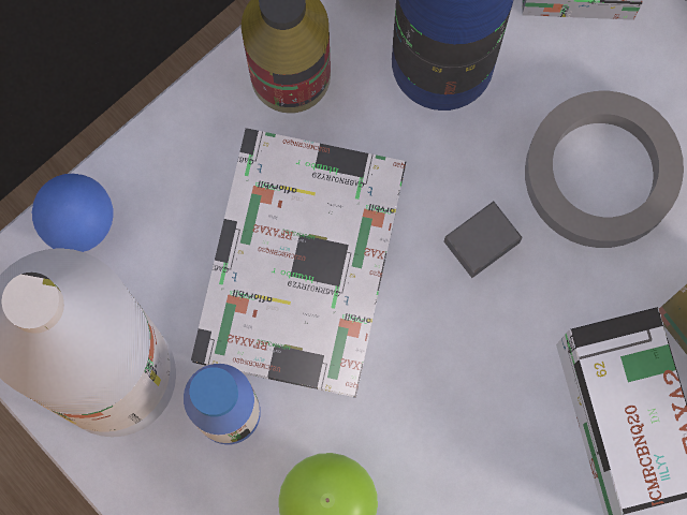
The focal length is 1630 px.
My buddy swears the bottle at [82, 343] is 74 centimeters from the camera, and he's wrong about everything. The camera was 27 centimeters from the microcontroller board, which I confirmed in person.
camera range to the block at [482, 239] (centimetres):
116
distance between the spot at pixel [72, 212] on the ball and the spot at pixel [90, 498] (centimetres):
20
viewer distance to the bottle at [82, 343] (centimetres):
90
